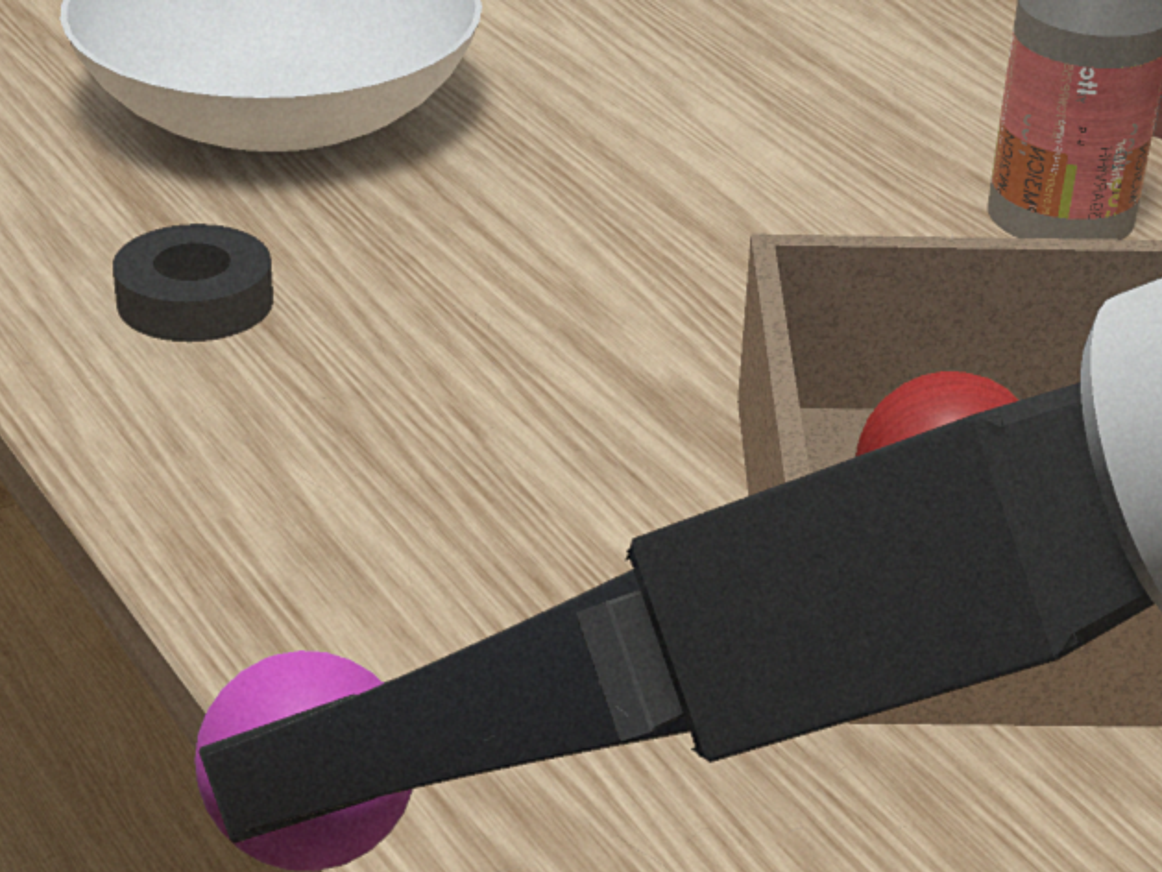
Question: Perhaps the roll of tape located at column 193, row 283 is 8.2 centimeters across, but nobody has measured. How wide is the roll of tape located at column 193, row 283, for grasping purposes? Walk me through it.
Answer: Distance ≈ 99.3 cm
Edge pixels: (115, 282), (272, 282)
Apparent span = 272 - 115 = 157 px
Focal length ≈ 2420 px
True span = distance * apparent span / focal length = 99.3 * 157 / 2420 = 6.4 cm
